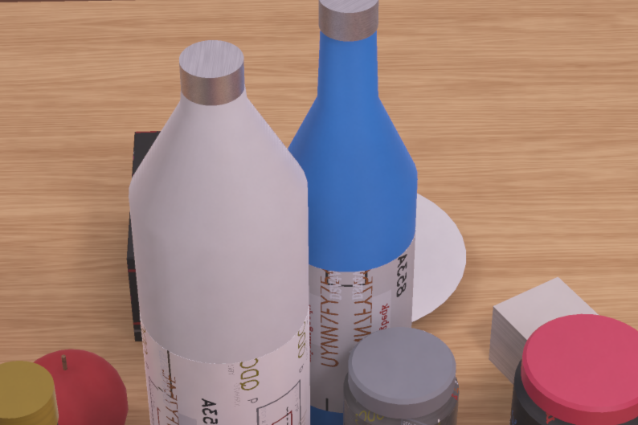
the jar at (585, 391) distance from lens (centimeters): 89.7
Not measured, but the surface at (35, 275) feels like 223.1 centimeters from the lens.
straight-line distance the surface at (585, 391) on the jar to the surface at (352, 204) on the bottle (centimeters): 15.4
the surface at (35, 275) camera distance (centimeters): 115.4
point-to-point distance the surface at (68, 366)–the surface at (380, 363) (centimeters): 19.1
